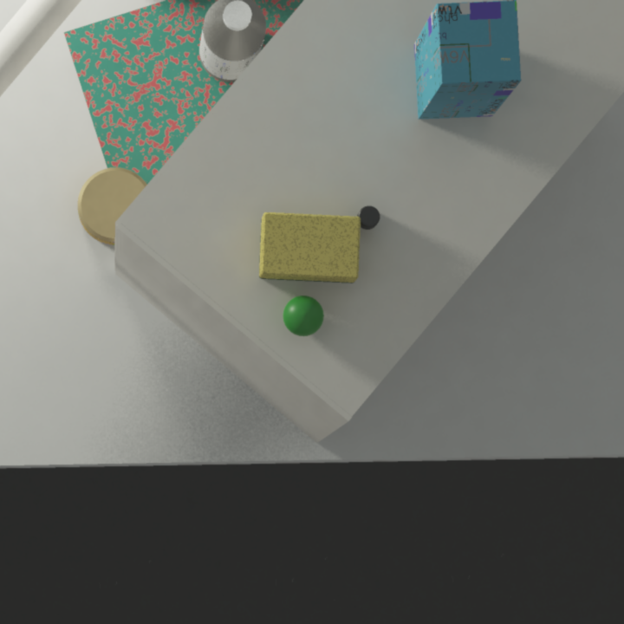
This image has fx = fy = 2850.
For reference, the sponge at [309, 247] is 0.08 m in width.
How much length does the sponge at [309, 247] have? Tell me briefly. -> It's 0.12 m long.
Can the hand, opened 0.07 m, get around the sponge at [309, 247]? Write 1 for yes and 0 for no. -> 0
